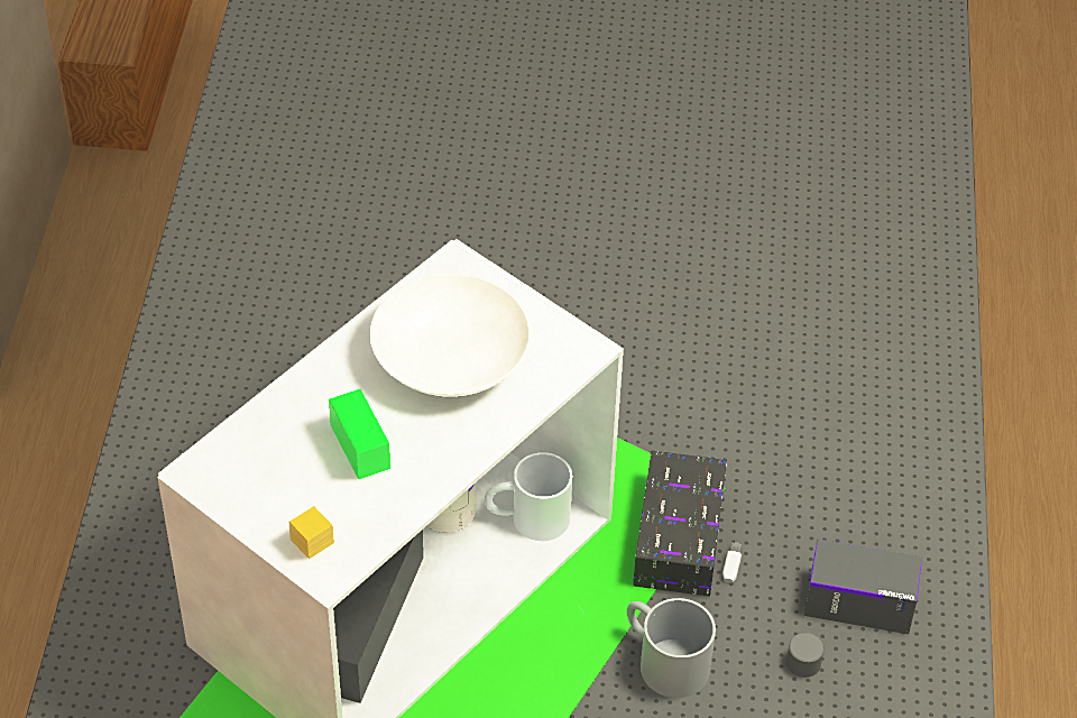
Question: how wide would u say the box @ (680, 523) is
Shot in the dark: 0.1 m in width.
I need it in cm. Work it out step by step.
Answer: Distance ≈ 280.5 cm
Opposite edges: (642, 518), (718, 528)
Apparent size = sqrt((718 - 642)^2 + (528 - 518)^2) = 77 px
Focal length ≈ 2300 px
True size = distance * apparent size / focal length = 280.5 * 77 / 2300 = 9.4 cm
